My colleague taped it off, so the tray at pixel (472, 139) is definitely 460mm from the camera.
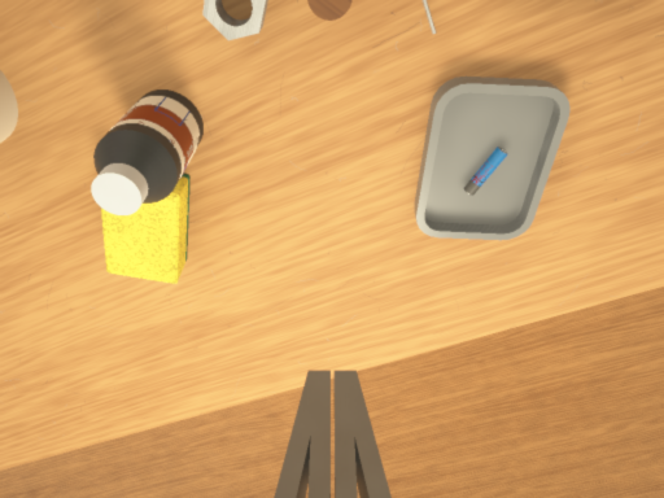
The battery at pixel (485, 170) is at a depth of 467mm.
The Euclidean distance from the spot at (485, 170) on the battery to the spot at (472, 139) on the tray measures 33mm.
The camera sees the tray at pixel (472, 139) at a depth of 460mm.
